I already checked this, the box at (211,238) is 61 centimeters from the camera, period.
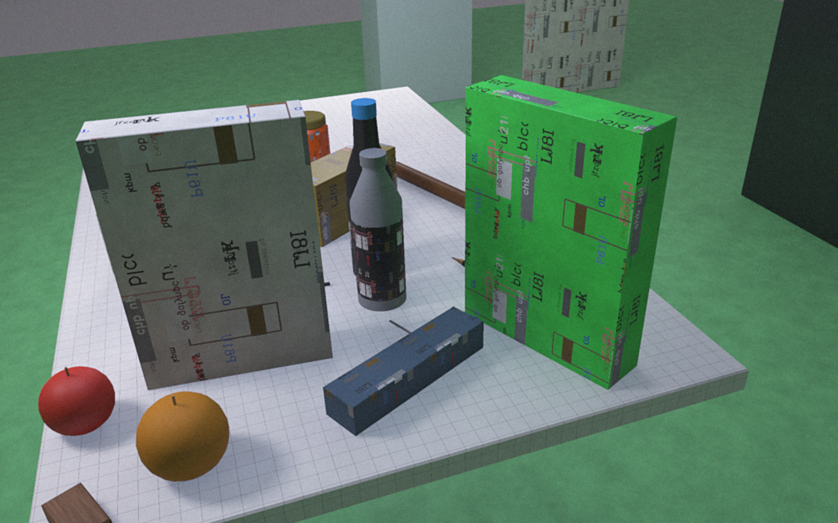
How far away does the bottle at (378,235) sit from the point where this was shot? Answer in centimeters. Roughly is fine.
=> About 73 centimeters
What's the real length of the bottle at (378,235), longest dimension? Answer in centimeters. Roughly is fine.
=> About 18 centimeters
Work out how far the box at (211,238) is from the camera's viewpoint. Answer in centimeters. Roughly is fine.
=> 61 centimeters
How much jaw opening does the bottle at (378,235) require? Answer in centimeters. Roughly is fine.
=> About 5 centimeters
